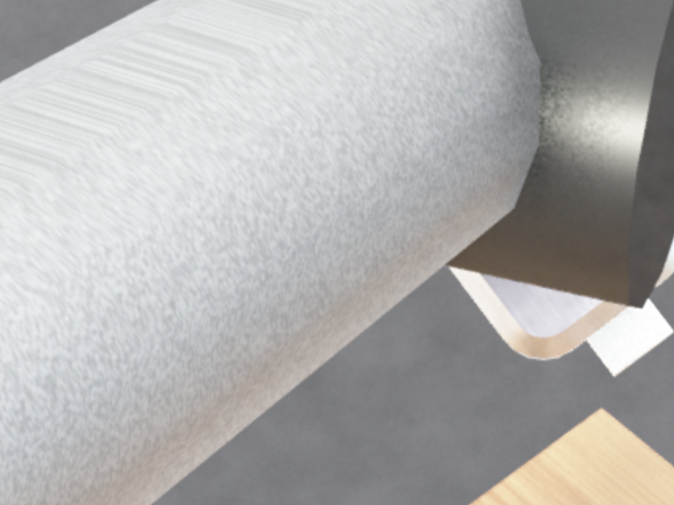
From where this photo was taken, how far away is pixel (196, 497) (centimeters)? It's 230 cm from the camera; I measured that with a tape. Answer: It's 230 cm.
